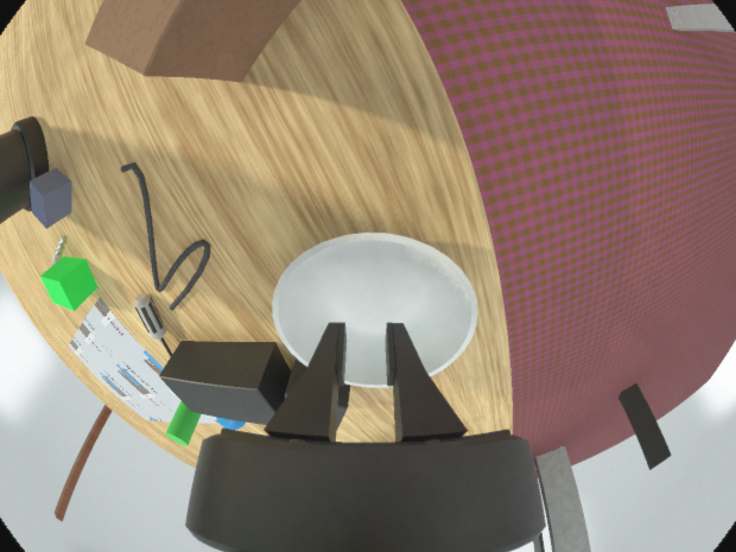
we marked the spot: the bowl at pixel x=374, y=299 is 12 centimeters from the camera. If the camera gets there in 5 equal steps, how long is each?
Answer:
2.4 centimeters.
